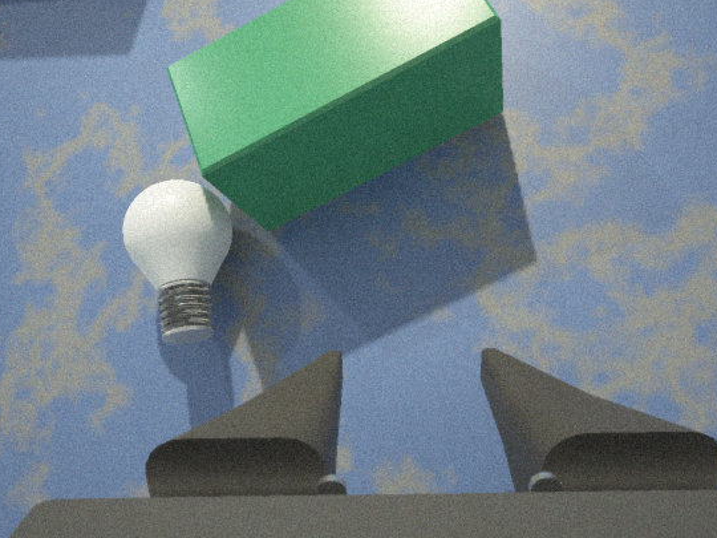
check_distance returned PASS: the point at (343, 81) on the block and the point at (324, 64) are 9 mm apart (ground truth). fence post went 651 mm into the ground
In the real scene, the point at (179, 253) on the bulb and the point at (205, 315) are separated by 21 mm, point to point.
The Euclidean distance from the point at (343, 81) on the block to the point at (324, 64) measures 9 mm.
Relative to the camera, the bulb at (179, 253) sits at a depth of 171 mm.
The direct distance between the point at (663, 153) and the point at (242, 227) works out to 146 mm.
